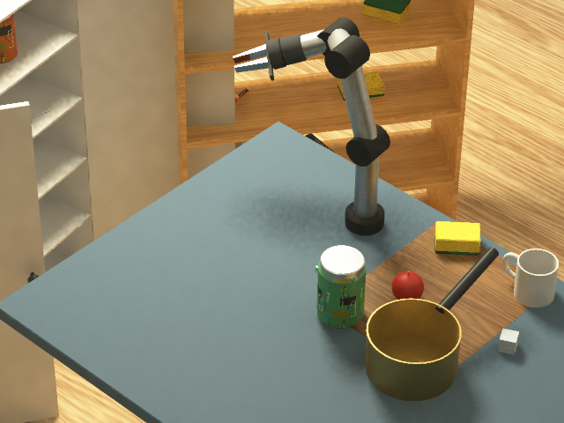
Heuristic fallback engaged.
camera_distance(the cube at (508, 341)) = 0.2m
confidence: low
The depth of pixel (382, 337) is 3.5m.
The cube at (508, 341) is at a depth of 3.4m.
